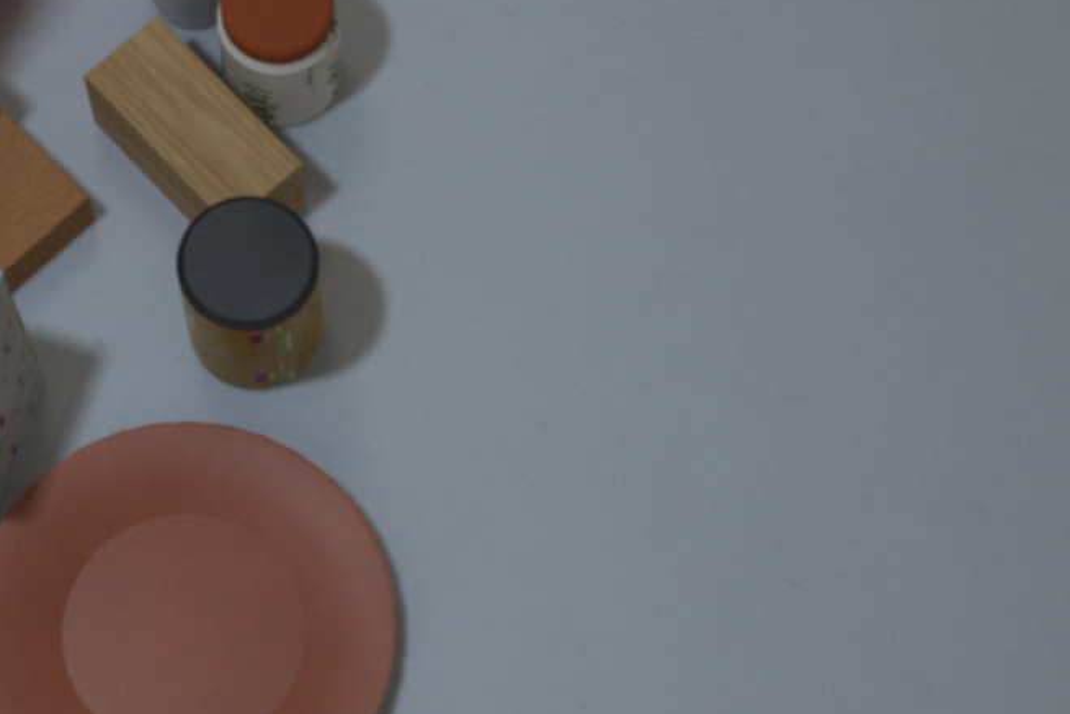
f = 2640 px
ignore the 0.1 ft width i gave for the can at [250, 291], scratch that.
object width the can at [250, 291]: 0.2 ft
